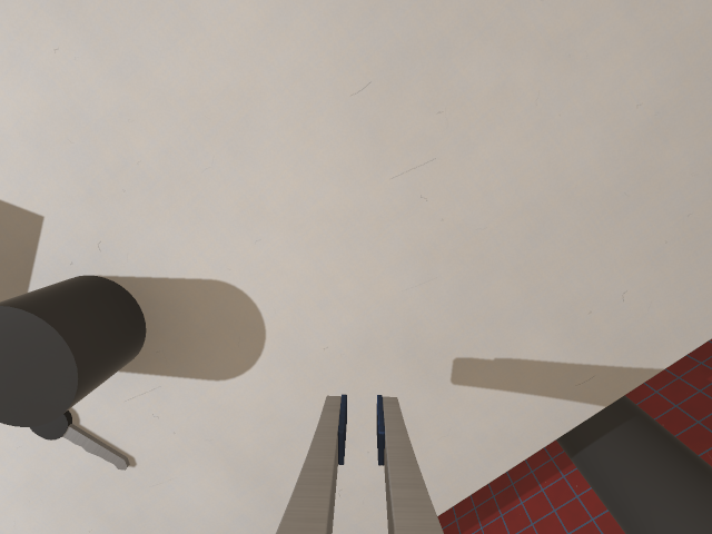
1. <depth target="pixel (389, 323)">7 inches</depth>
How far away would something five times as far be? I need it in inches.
35 inches.
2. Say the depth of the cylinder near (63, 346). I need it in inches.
About 5.3 inches.
